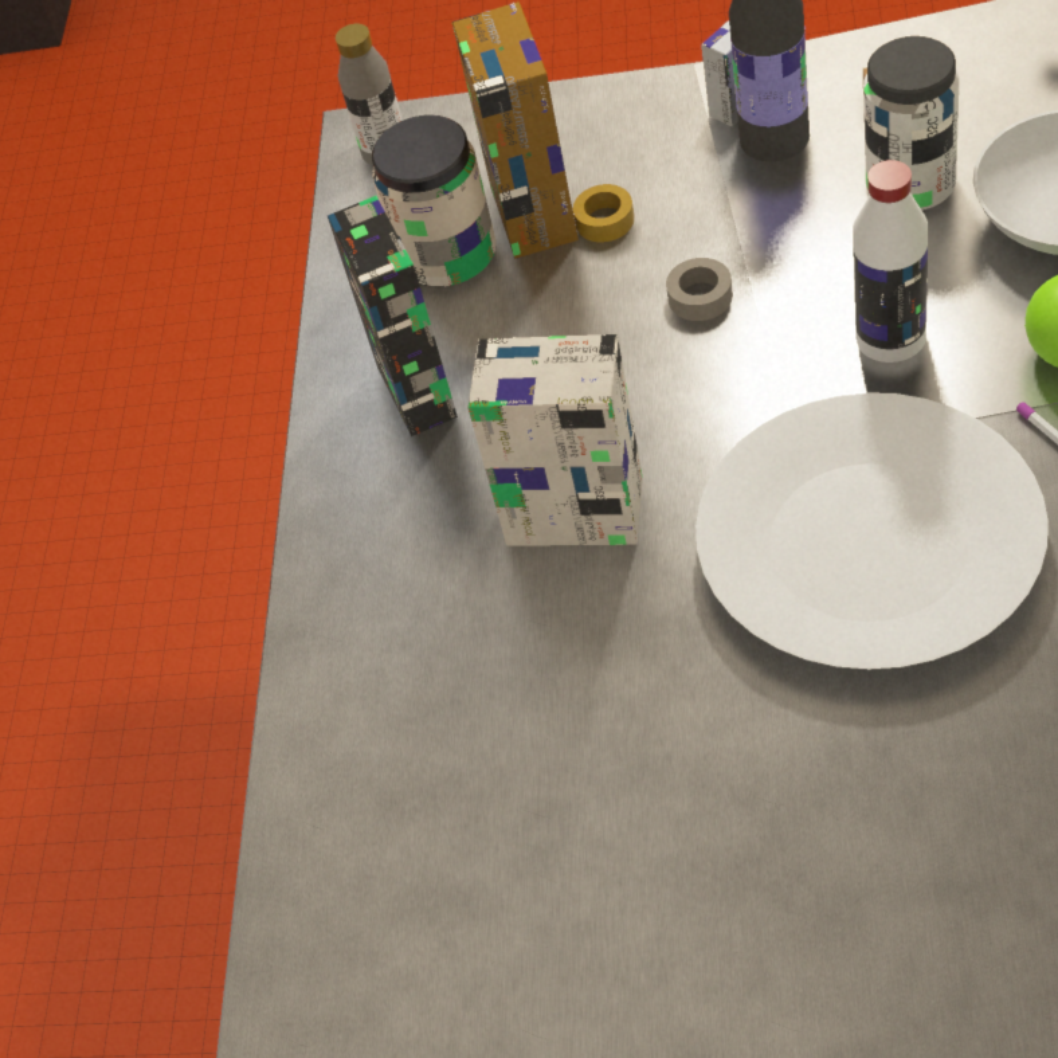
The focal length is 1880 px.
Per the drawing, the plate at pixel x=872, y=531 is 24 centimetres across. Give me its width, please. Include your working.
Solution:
Actual size ≈ 24.0 cm (from the question)
Answer: 24.0 cm
